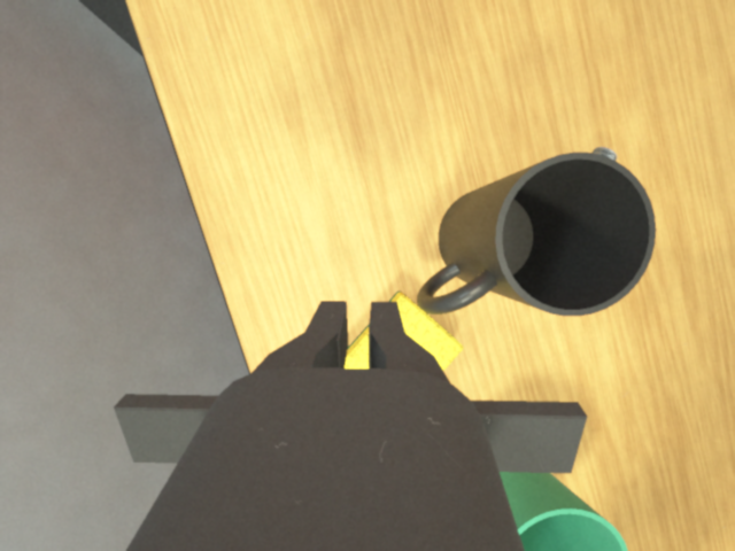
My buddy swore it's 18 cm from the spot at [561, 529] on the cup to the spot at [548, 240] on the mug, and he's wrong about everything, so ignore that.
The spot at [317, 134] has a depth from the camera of 26.7 cm.
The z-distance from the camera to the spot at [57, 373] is 50.2 cm.
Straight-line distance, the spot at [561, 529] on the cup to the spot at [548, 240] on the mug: 20.1 cm.
